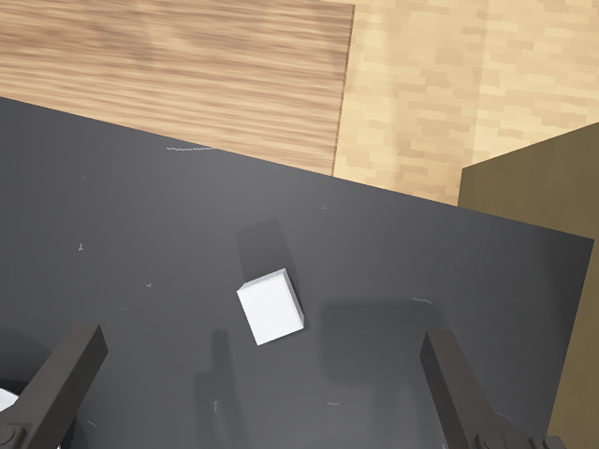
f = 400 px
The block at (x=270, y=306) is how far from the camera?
236 millimetres
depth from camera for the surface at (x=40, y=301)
272 millimetres
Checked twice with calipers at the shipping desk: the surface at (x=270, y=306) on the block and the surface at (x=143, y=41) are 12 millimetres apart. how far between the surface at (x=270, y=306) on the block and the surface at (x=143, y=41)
Roughly 197 millimetres. The 12 millimetres figure must have the wrong number or unit.
